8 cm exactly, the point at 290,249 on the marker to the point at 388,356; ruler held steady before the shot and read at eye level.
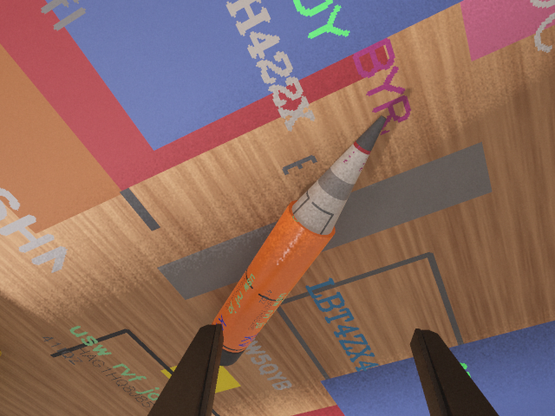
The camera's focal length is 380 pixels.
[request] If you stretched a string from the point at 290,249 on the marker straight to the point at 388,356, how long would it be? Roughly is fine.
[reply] It comes to 8 cm.
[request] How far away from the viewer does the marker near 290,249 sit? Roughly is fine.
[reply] It's 10 cm away.
